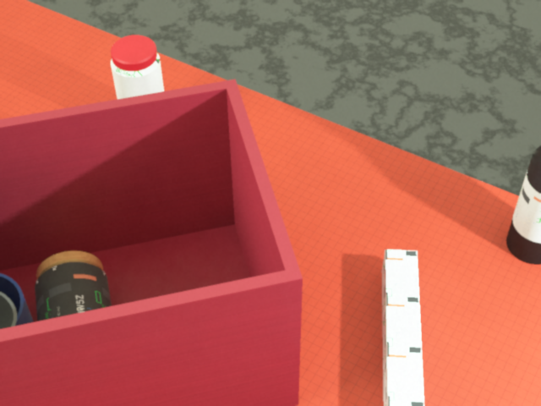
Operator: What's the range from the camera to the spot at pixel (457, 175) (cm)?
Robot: Approx. 110.6 centimeters.
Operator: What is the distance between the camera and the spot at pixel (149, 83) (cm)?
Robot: Approx. 108.3 centimeters.
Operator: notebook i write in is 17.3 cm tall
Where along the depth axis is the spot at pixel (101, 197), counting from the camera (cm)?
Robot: Approx. 96.2 centimeters.
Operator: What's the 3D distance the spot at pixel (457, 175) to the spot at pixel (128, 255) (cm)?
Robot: Approx. 42.2 centimeters.
